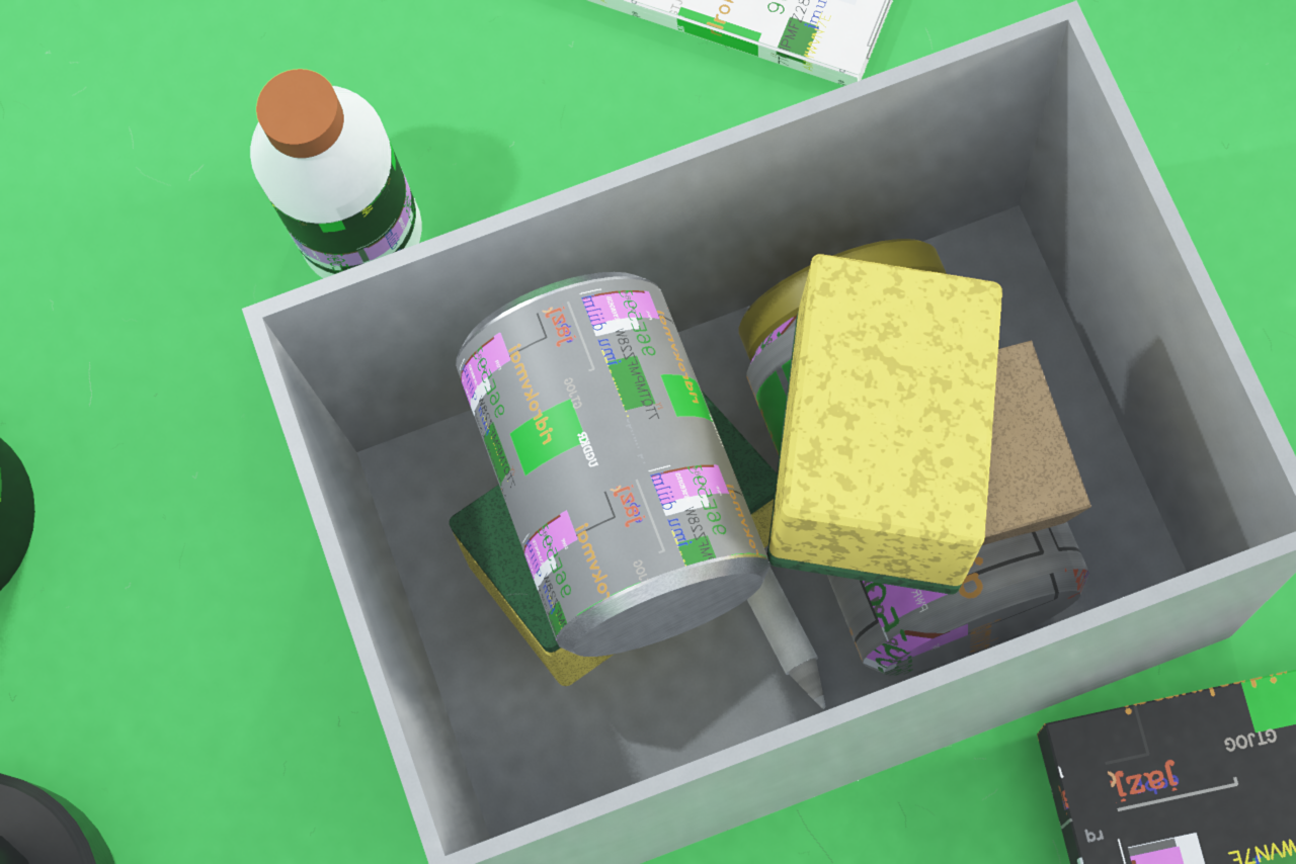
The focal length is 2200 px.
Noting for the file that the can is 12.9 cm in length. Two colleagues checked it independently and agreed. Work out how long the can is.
12.9 cm

